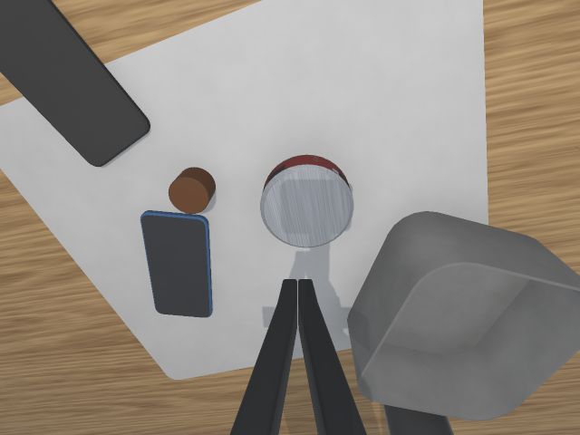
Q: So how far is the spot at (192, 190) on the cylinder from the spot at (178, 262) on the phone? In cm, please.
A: ~10.5 cm.
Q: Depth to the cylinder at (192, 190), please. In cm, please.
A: ~28.3 cm.
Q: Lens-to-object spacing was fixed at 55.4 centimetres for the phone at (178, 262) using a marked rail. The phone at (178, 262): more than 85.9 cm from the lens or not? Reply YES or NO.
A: NO.
